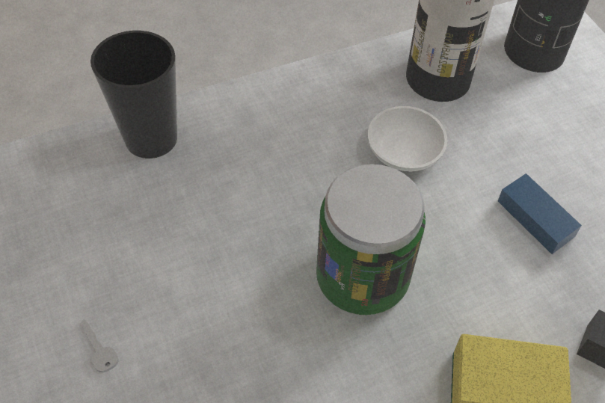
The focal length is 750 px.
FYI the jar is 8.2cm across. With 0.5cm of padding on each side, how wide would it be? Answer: It works out to 9.2cm.
